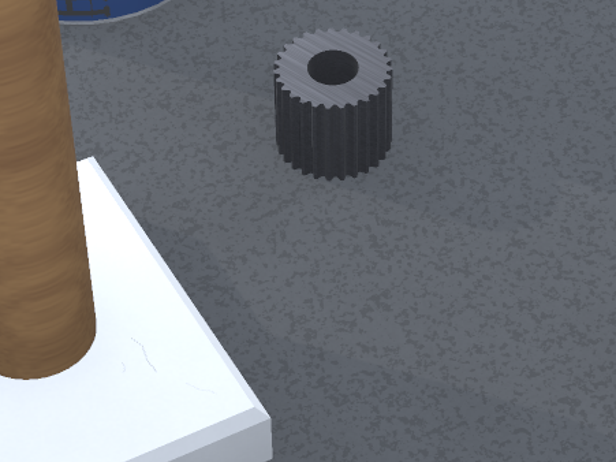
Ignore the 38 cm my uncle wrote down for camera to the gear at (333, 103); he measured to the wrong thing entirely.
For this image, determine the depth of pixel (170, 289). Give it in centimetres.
41.8
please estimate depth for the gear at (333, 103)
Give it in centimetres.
44.4
